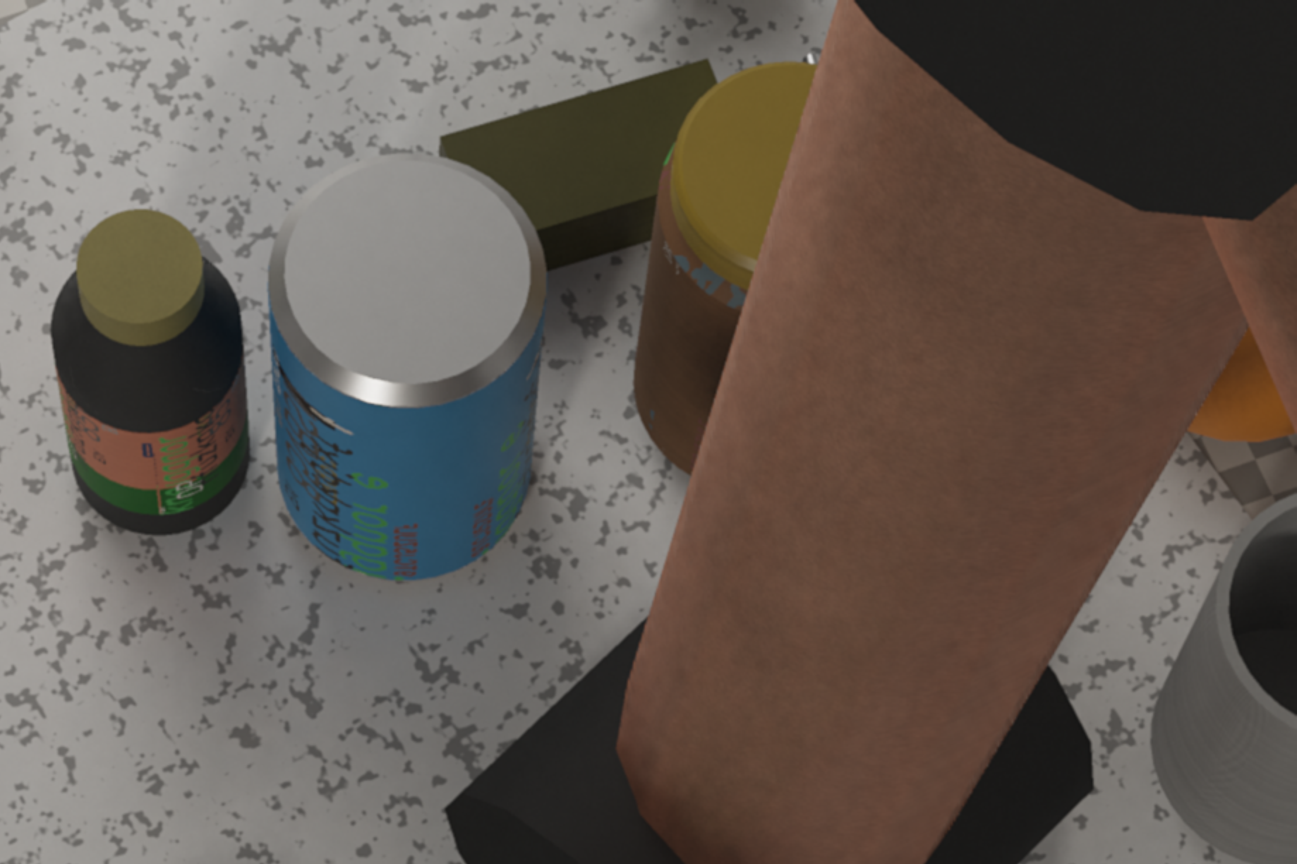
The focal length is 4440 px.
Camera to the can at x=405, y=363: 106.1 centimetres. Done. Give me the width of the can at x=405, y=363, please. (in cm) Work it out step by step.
Distance ~ 106.1 cm (given)
Opposite edges: (271, 367), (539, 367)
Span in pixels = 539 - 271 = 268 px
Actual span = distance * span in pixels / focal length = 106.1 * 268 / 4440 = 6.4 cm
